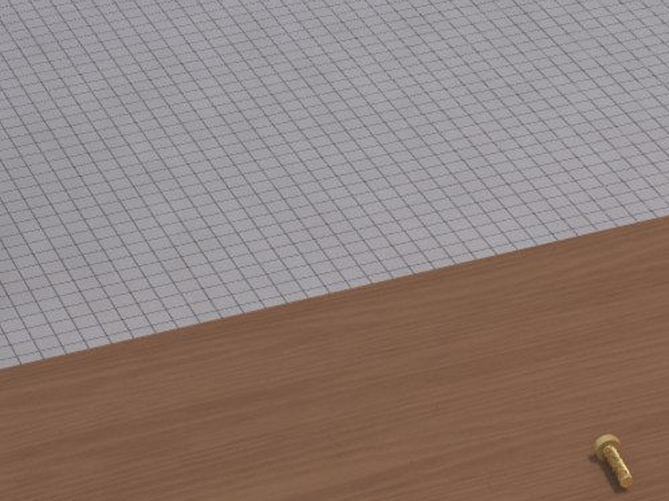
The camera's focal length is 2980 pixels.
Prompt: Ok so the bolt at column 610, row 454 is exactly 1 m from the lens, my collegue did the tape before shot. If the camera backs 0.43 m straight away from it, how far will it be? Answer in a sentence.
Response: That would be 1.43 m.

